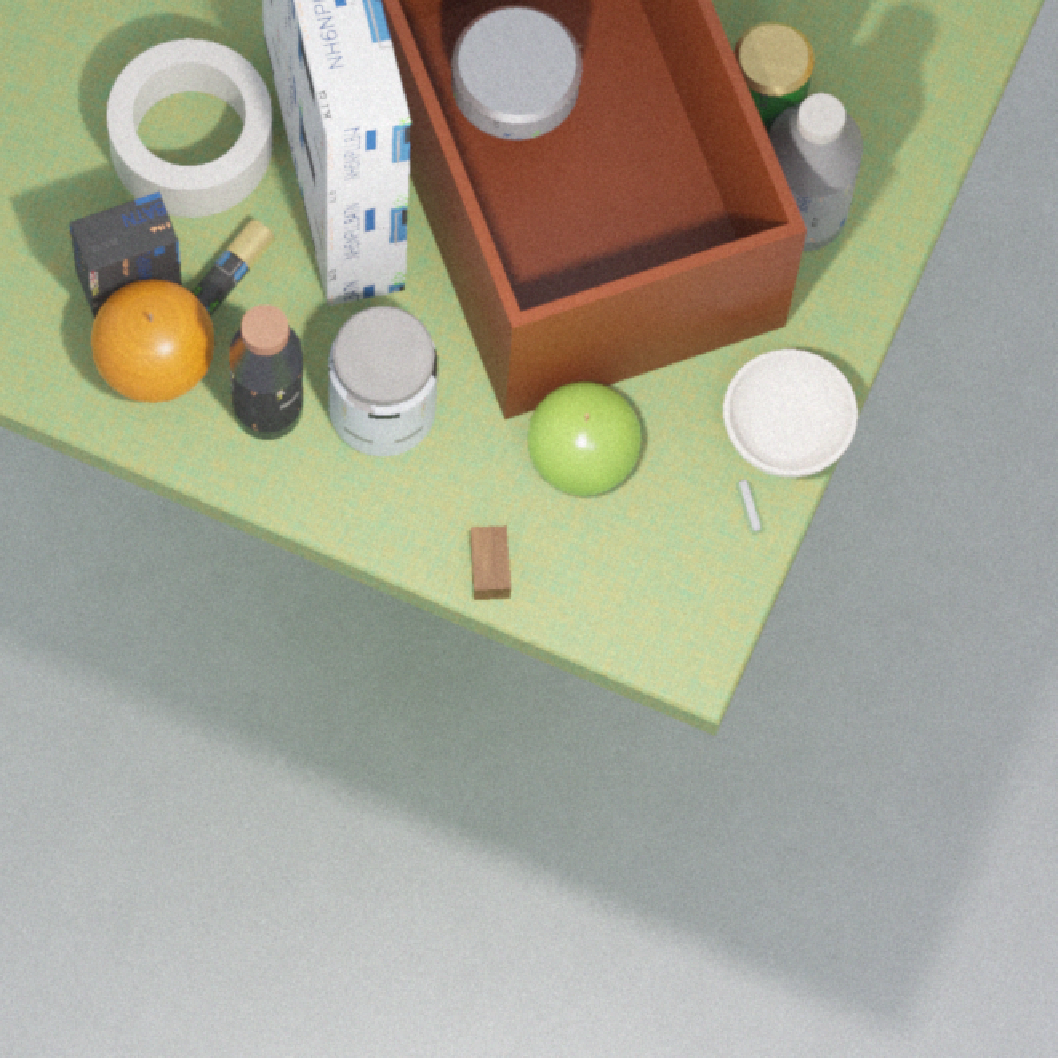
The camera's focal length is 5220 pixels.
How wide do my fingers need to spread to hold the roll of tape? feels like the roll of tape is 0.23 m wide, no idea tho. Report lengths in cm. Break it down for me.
Depth ~ 348.0 cm
Edge pixels: (109, 128), (271, 128)
Apparent span = 271 - 109 = 162 px
True span = depth * apparent span / focal length = 348.0 * 162 / 5220 = 10.8 cm
